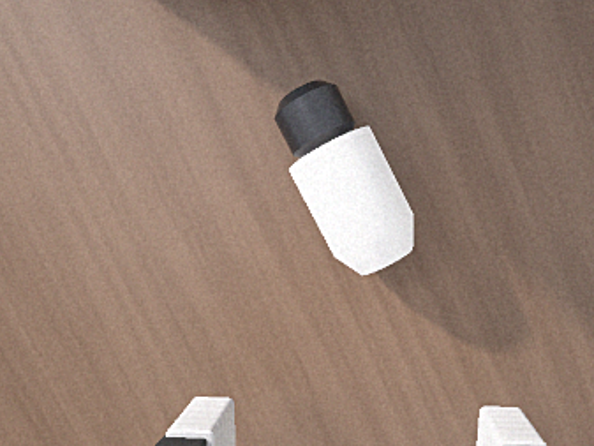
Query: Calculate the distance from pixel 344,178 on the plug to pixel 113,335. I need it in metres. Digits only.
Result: 0.08
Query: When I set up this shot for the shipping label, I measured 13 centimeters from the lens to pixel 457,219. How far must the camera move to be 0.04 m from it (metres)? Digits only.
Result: 0.09
